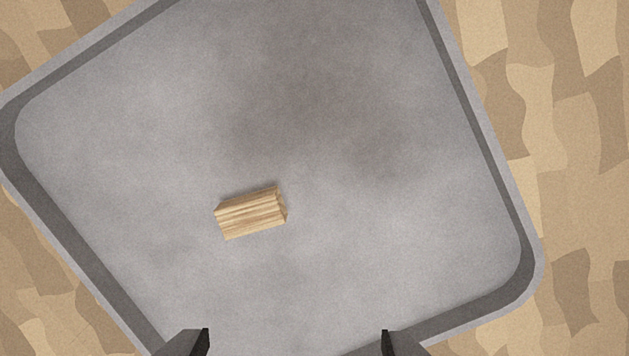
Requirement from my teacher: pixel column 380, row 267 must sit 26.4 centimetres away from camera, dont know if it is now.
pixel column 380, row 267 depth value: 28.1 centimetres.
